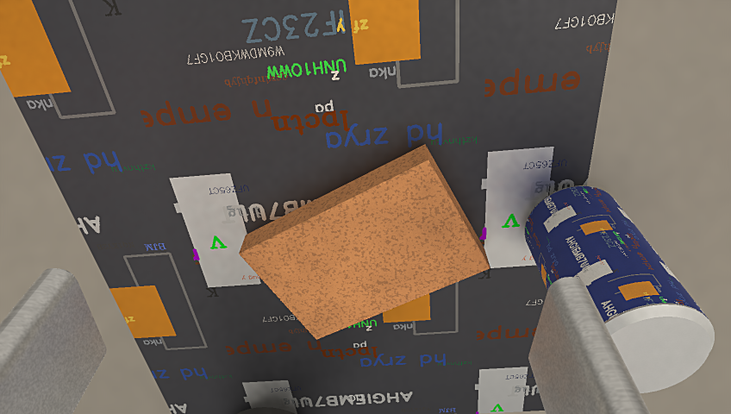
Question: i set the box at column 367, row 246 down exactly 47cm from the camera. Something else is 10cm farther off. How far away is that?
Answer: 57cm

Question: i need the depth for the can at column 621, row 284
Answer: 35.3cm

